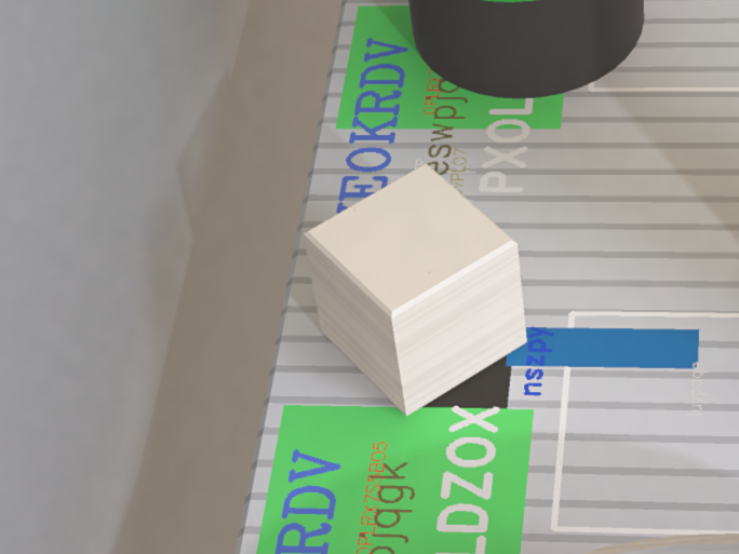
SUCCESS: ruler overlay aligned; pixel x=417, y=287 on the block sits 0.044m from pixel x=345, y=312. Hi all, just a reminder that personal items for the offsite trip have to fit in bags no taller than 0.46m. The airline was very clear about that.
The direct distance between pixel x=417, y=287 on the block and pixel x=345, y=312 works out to 0.044m.
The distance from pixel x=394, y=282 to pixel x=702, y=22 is 0.249m.
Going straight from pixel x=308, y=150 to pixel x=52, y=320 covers 0.503m.
